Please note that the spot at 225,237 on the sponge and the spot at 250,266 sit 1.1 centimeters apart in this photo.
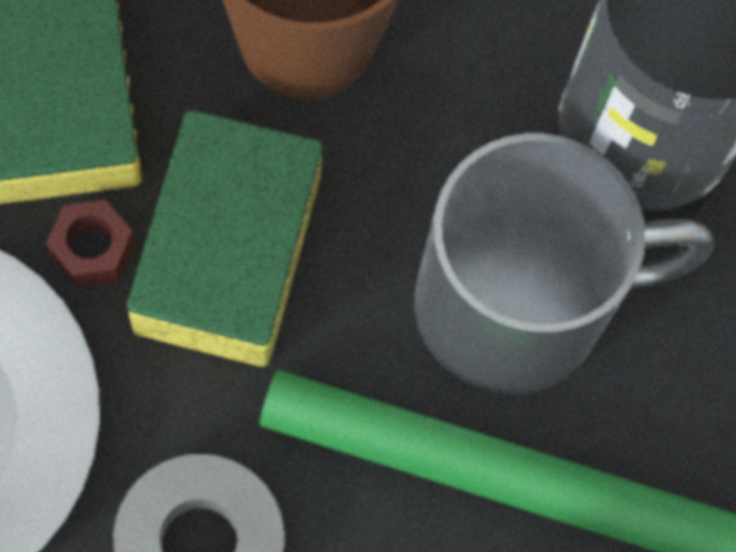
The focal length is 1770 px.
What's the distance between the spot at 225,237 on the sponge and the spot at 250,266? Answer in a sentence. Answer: In the real scene, the spot at 225,237 on the sponge and the spot at 250,266 are separated by 1.1 centimeters, point to point.
